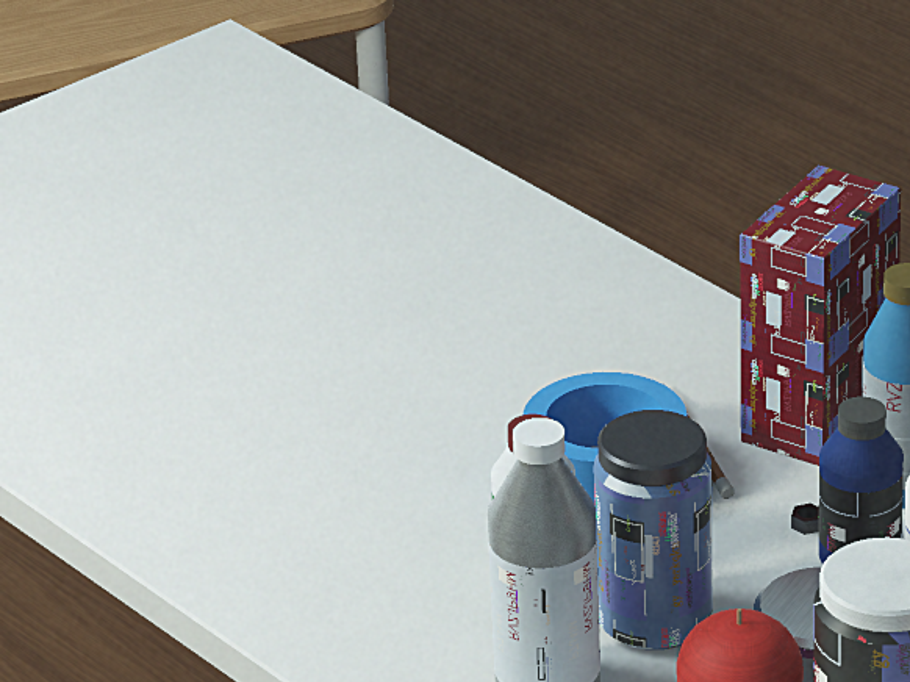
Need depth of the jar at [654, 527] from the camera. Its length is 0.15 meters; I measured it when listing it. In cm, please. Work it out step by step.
Physical size ≈ 15.0 cm, as given
Edges: (651, 410), (656, 649)
Apparent size = √((656 - 651)² + (649 - 410)²) = 239 px
Focal length ≈ 4180 px
Depth = focal length · physical size / apparent size = 4180 · 15.0 / 239 = 262.3 cm
